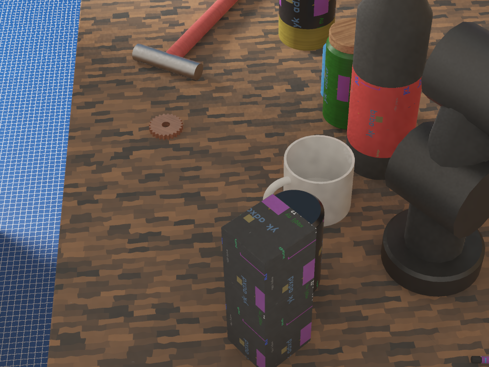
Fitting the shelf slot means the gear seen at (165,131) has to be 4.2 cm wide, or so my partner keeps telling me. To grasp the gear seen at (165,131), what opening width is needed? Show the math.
Distance ≈ 123.2 cm
Endpoints: (149, 126), (183, 126)
Span in the image = 183 − 149 = 34 px
Focal length ≈ 880 px
Real span = distance × span in the image / focal length = 123.2 × 34 / 880 = 4.8 cm
